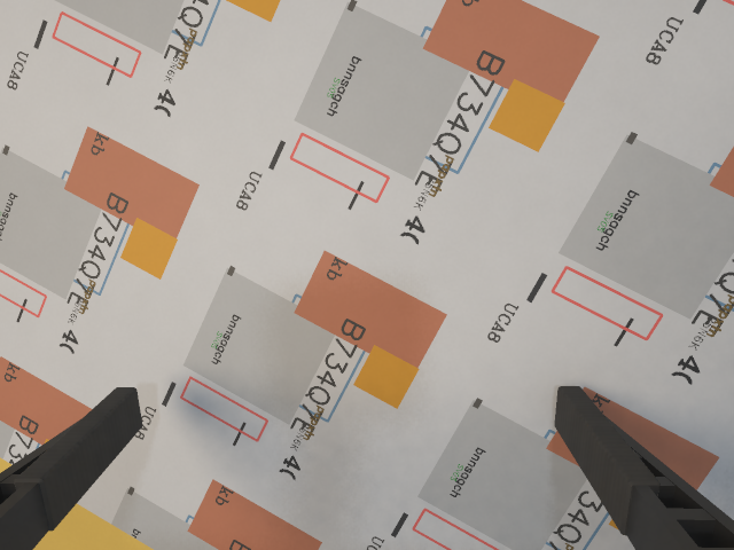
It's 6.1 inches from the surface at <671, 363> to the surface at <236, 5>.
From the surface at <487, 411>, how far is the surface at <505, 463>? It comes to 0.6 inches.
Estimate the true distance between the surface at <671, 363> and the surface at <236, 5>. You said it's 6.1 inches.
